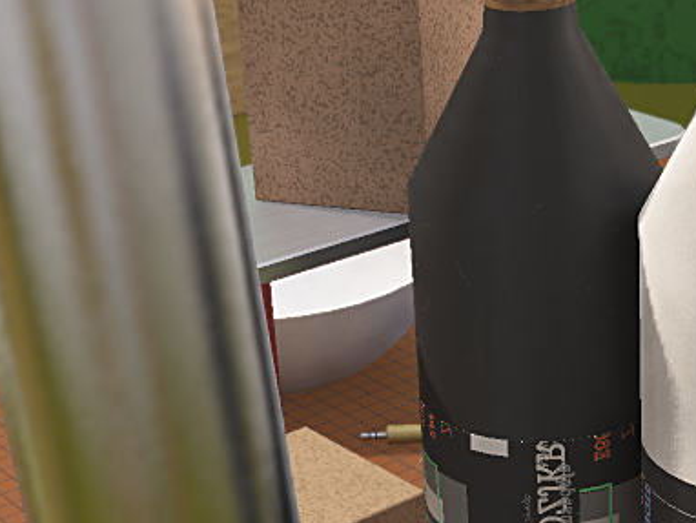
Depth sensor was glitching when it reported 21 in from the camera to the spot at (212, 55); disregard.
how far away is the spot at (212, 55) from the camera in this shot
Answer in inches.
18 in
